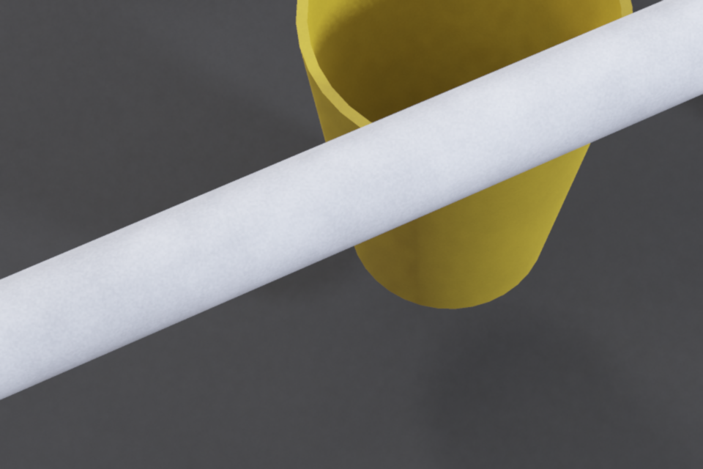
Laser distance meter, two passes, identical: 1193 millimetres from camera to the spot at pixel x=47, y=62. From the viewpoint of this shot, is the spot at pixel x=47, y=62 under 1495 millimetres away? Yes
